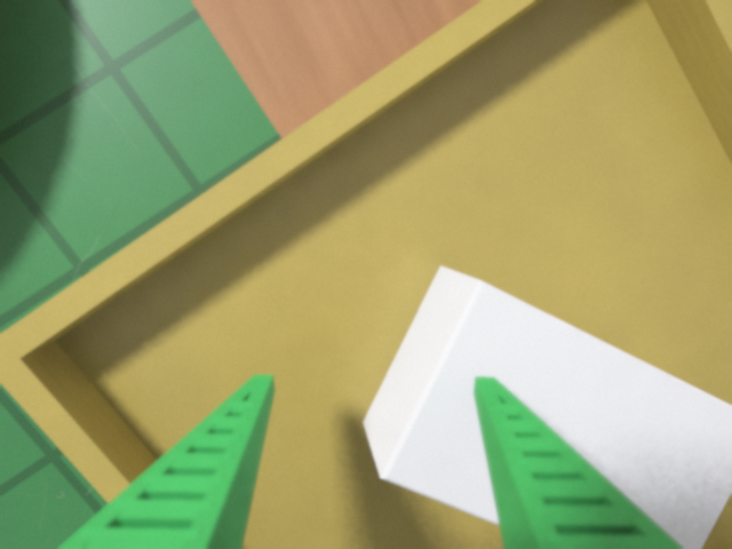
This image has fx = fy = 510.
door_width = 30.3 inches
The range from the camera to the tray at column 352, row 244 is 5.4 inches.
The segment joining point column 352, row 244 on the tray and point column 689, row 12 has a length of 4.1 inches.
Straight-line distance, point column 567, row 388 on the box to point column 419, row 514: 2.5 inches.
